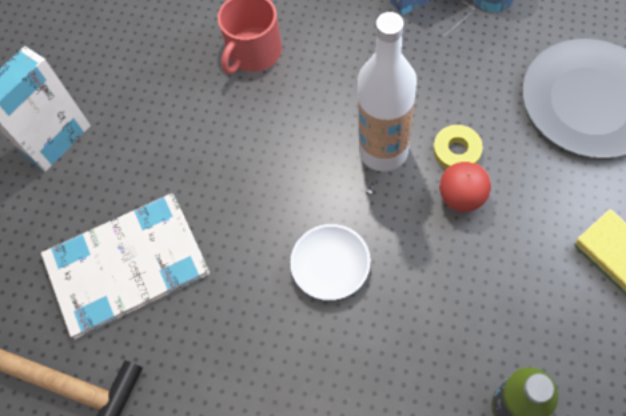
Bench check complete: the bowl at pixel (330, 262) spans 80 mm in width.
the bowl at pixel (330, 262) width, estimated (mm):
80
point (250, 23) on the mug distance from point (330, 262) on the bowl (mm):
322
